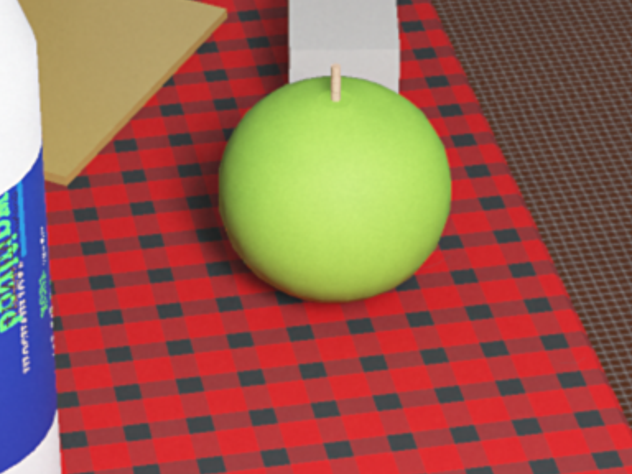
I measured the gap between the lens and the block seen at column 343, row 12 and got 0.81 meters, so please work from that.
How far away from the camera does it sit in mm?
810 mm
